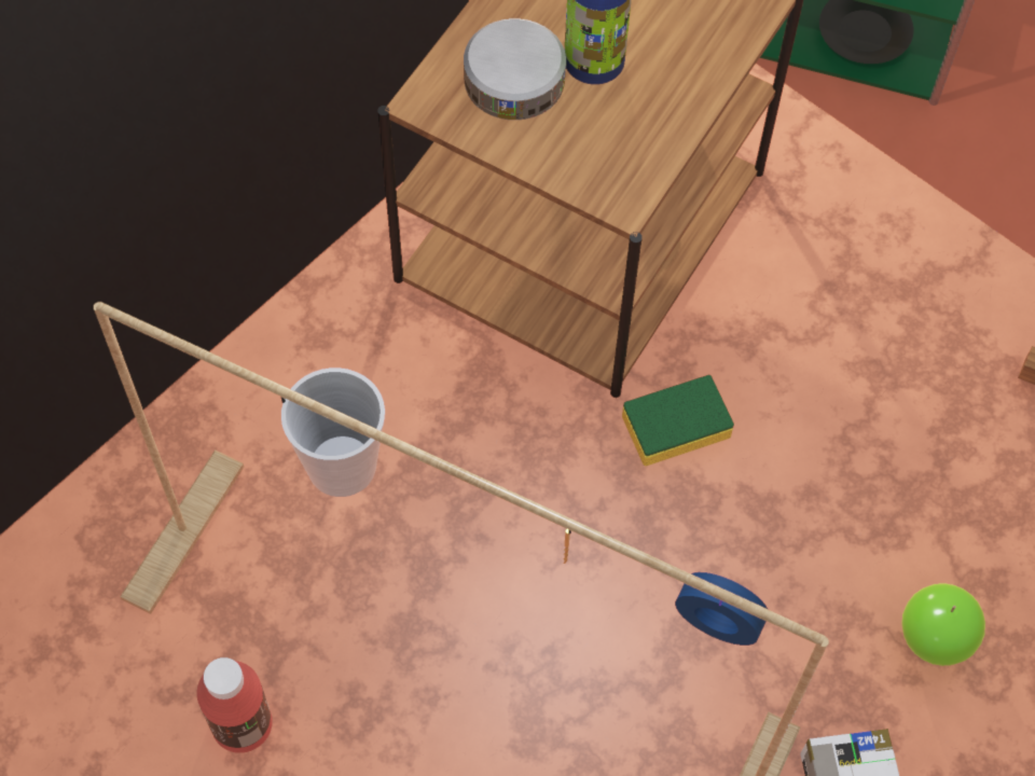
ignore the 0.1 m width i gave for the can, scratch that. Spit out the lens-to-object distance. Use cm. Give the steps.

Actual span ≈ 8.3 cm
Endpoints: (464, 69), (565, 69)
Apparent span = 565 - 464 = 101 px
Focal length ≈ 1810 px
Depth = focal length * actual span / apparent span = 1810 * 8.3 / 101 = 148.7 cm
